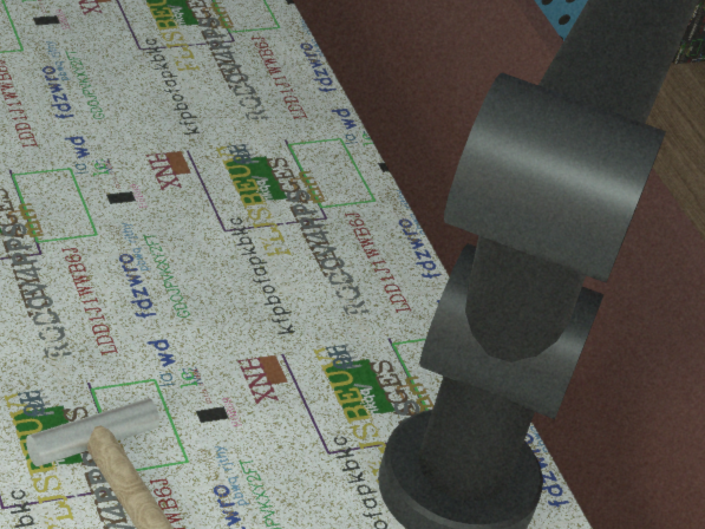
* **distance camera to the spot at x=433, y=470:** 1.5 m
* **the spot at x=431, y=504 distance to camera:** 1.5 m
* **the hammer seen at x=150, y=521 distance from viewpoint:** 1.5 m
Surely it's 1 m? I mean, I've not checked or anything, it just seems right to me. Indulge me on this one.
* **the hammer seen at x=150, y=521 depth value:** 1.5 m
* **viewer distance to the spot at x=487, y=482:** 1.5 m
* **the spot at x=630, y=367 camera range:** 1.7 m
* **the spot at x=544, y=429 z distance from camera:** 1.8 m
